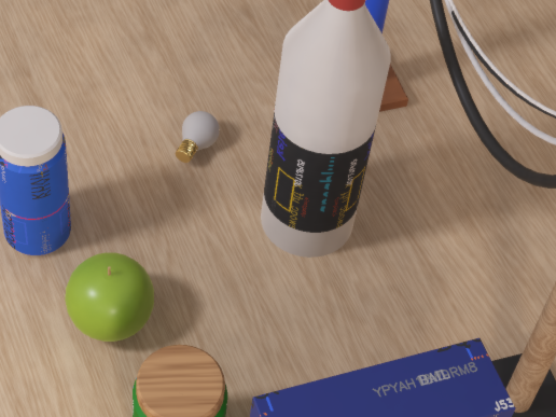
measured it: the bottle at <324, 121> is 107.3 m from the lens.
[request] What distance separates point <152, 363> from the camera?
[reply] 102.8 cm.
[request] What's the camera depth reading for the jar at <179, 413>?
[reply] 100.5 cm.
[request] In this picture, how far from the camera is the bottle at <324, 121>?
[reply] It looks closer to 107.3 cm, so I'd double-check that 107.3 m.
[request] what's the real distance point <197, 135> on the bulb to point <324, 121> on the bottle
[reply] 22.6 cm.
